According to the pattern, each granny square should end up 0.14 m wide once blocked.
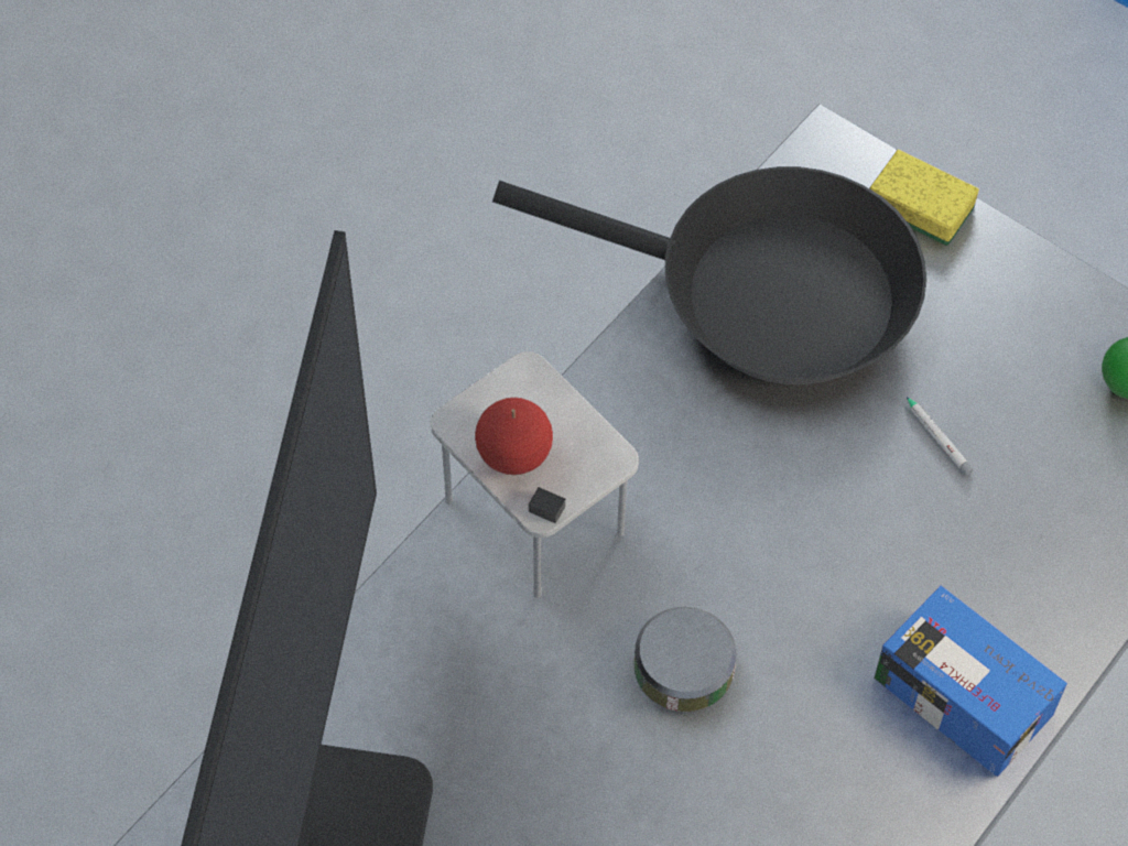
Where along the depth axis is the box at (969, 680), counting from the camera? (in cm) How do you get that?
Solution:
Real size: about 9.5 cm
Edge pixels: (932, 724), (1004, 634)
Size in the image = sqrt((1004 - 932)^2 + (724 - 634)^2) = 115 px
Focal length: about 2360 px
Distance = focal length * real size / size in the image = 2360 * 9.5 / 115 = 195.0 cm
